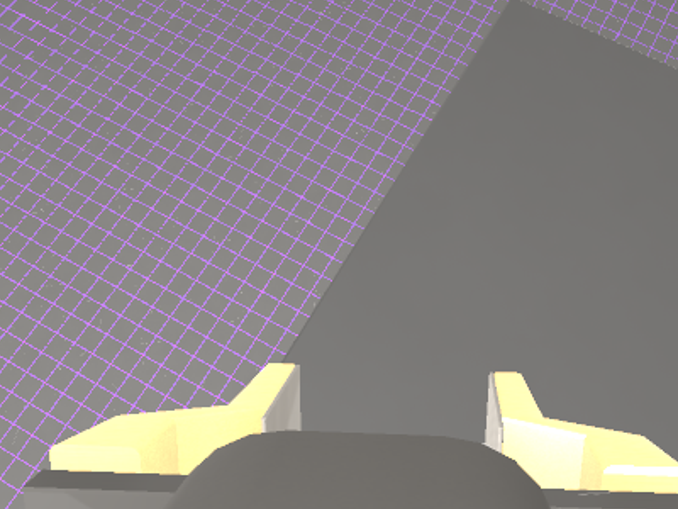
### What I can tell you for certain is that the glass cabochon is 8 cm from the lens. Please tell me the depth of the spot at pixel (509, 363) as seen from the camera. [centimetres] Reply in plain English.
That's 34.3 centimeters.

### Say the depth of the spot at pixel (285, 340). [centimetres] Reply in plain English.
The spot at pixel (285, 340) sits about 111.3 centimeters away.

